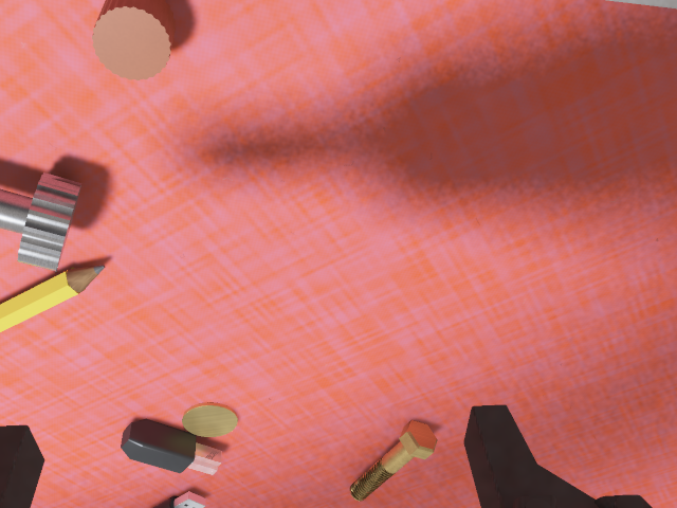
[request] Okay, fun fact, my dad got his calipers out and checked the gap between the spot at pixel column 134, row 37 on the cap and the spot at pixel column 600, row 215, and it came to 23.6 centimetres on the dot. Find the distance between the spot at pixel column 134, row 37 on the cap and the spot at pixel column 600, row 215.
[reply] 23.6 centimetres
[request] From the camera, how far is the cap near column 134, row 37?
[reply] Roughly 22.6 centimetres
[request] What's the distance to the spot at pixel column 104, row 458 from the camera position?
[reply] Roughly 43.8 centimetres
